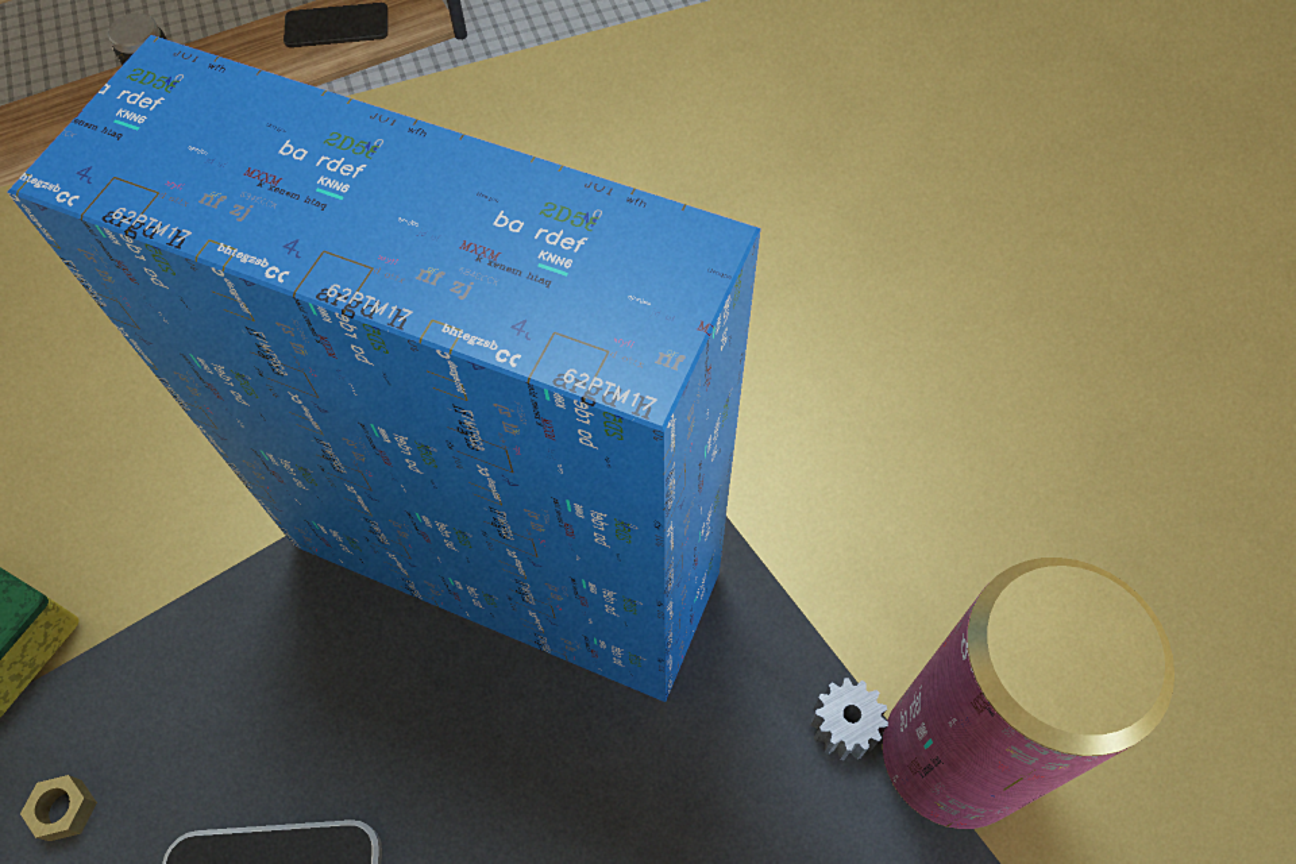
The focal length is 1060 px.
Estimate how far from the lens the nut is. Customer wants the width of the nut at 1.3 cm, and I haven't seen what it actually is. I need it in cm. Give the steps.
Actual size ≈ 2.2 cm
Edges: (31, 795), (85, 822)
Apparent size = √((85 - 31)² + (822 - 795)²) = 60 px
Distance from the camera = focal length × actual size / apparent size = 1060 × 2.2 / 60 = 38.9 cm
